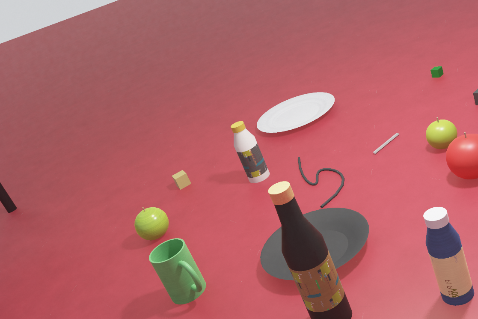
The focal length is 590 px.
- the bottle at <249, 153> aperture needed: 0.05 metres
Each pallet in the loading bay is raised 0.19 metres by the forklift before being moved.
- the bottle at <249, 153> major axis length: 0.15 metres
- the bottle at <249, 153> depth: 1.3 metres
